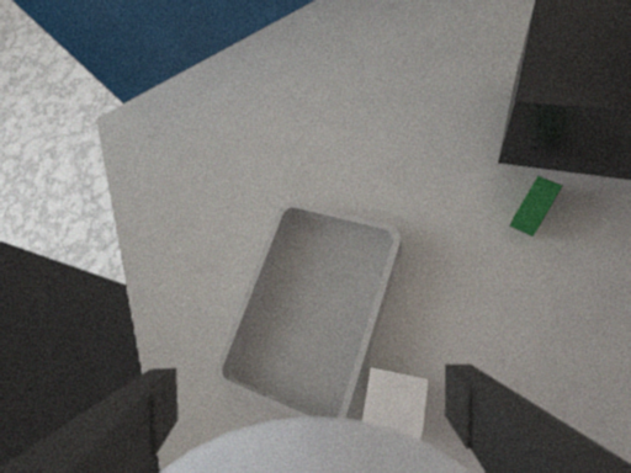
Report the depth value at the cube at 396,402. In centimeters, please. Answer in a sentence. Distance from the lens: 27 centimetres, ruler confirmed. The depth at the cube at 396,402 is 27 centimetres.
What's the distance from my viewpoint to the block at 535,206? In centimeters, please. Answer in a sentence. The depth at the block at 535,206 is 31 centimetres.
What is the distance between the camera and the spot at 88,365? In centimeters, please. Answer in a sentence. Seen from the camera, the spot at 88,365 lies at a depth of 69 centimetres.
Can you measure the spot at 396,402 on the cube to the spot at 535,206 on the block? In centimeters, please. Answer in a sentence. The vector from the spot at 396,402 on the cube to the spot at 535,206 on the block has a length of 18 centimetres.
